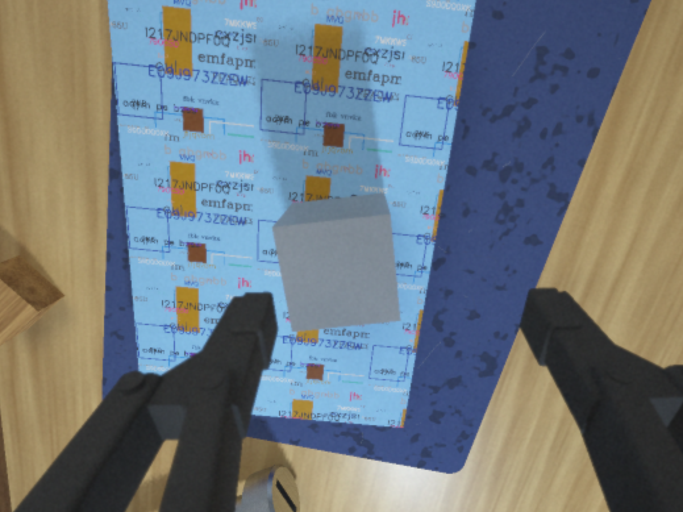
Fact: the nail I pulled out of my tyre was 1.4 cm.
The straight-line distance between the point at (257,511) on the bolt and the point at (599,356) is 22 cm.
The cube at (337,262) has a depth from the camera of 13.6 cm.
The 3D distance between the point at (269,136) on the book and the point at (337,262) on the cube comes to 6.3 cm.
